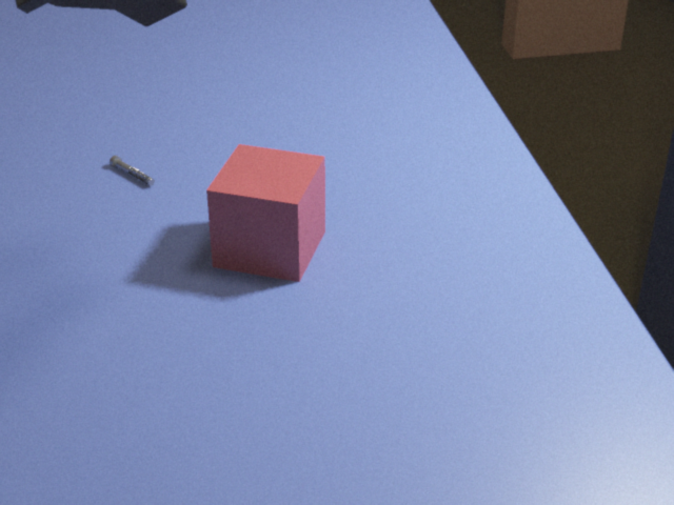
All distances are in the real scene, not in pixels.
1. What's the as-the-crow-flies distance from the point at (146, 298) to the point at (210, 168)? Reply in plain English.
About 10.9 centimetres, straight-line.
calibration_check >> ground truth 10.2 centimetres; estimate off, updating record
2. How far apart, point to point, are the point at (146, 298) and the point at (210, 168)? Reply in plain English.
According to the information above, 10.2 centimetres.
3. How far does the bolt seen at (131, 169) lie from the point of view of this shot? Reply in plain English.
51.6 centimetres.
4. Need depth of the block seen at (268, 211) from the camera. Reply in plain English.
That's 43.6 centimetres.
